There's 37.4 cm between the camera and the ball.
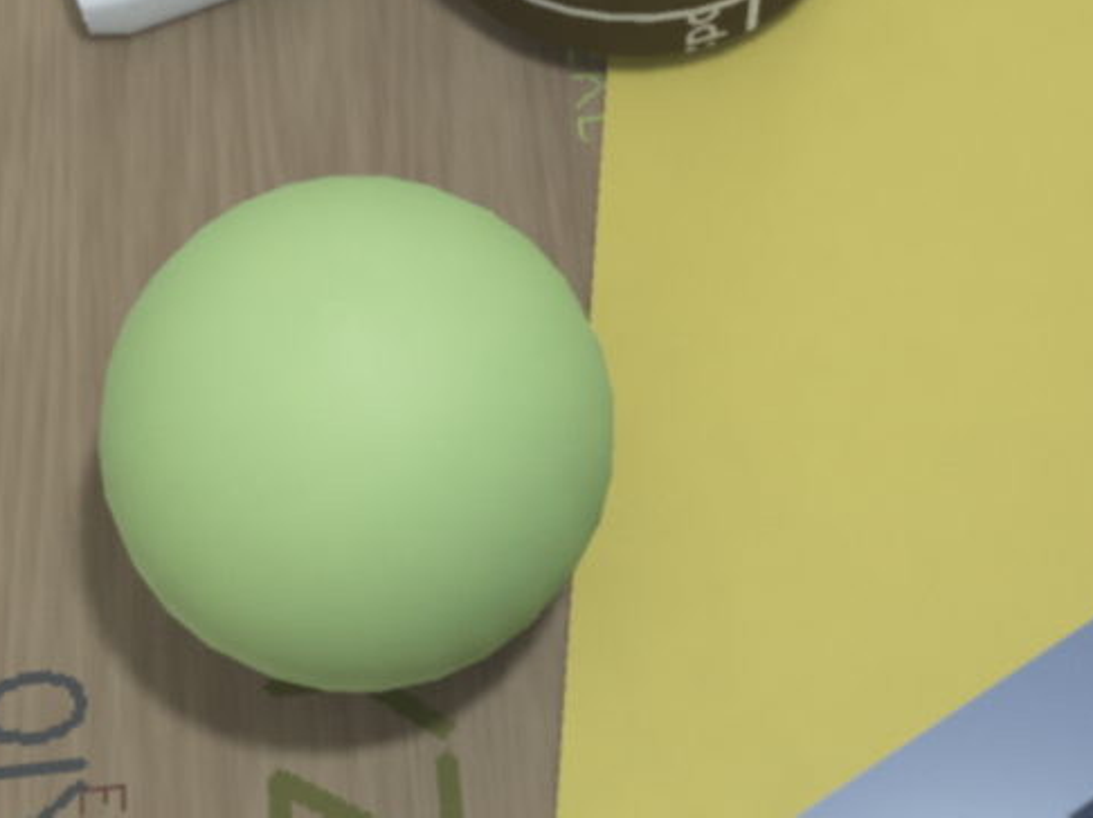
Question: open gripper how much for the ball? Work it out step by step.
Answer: Distance from the camera = 37.4 cm (as stated)
Edges: (100, 433), (612, 433)
Size in pixels = 612 - 100 = 512 px
Focal length ≈ 2250 px
True size = distance from the camera * size in pixels / focal length = 37.4 * 512 / 2250 = 8.5 cm
